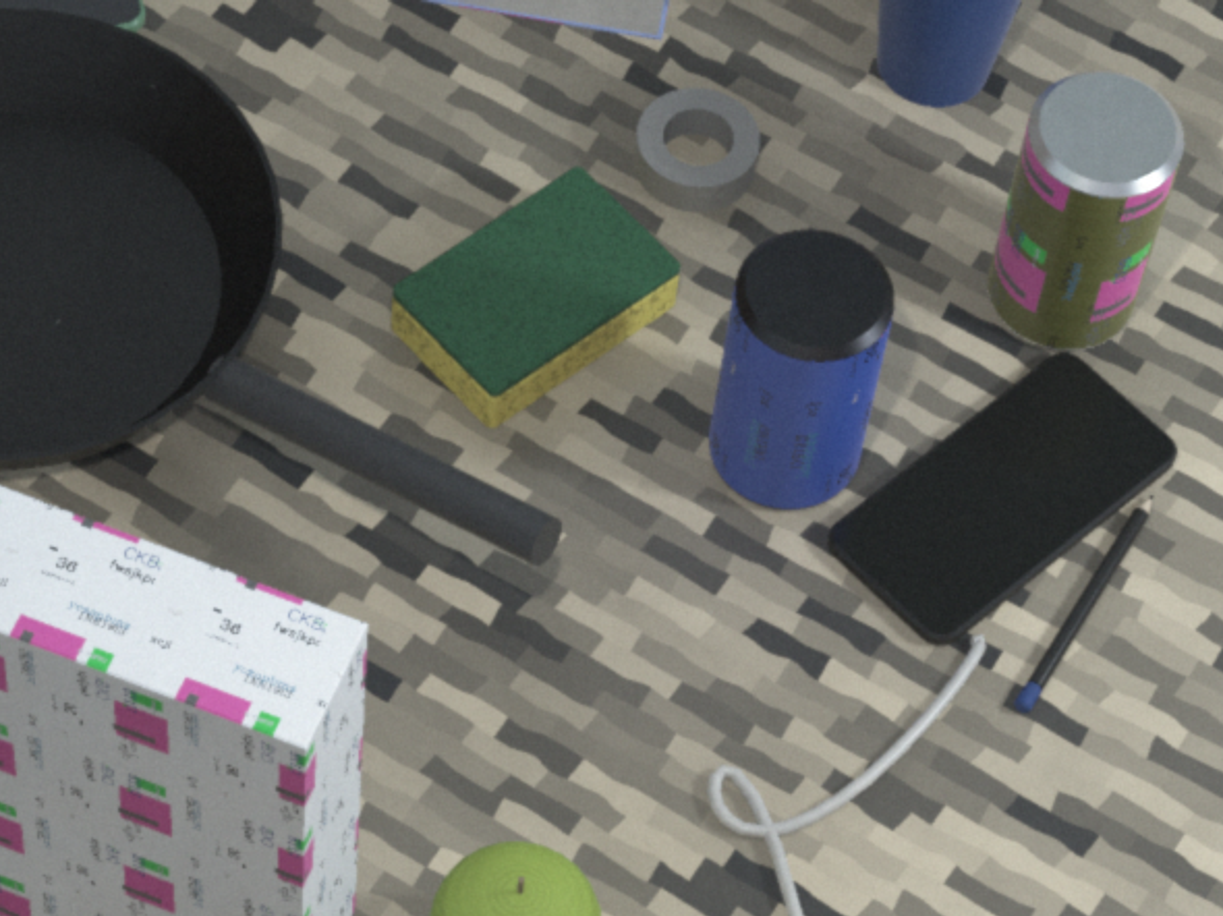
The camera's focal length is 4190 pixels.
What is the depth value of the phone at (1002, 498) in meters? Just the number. 1.81
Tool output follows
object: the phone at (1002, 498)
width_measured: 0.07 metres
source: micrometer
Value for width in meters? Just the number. 0.07
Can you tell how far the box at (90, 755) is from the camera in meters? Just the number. 1.41
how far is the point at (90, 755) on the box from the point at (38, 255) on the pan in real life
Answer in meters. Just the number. 0.4
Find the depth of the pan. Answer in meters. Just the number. 1.75
